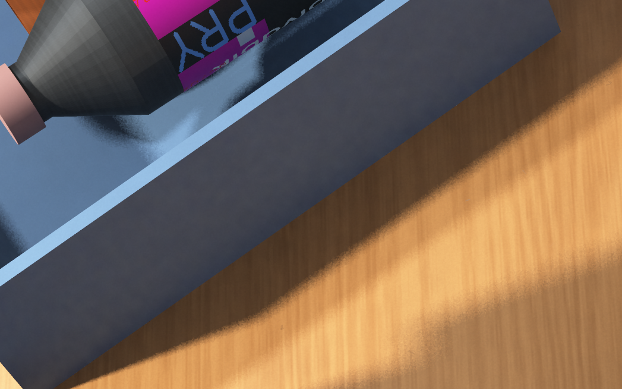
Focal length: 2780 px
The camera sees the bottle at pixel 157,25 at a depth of 107 cm.
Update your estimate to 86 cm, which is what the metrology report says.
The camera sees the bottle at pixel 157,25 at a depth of 86 cm.
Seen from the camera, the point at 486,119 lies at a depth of 90 cm.
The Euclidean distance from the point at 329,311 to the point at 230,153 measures 6 cm.
